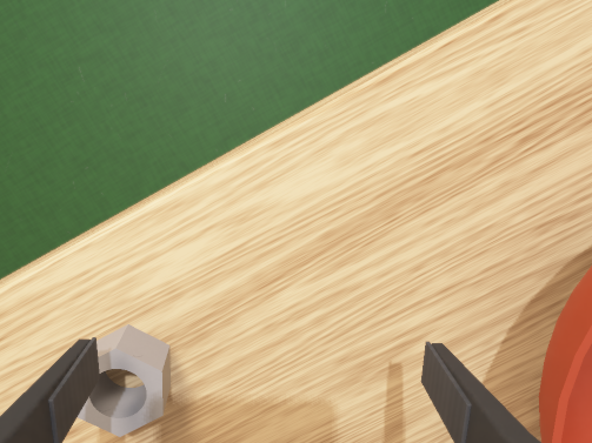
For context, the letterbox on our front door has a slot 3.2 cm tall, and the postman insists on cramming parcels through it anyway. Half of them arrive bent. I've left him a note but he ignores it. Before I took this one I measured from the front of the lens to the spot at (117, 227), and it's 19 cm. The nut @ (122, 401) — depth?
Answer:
20.4 cm
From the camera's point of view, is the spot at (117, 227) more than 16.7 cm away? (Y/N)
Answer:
Y
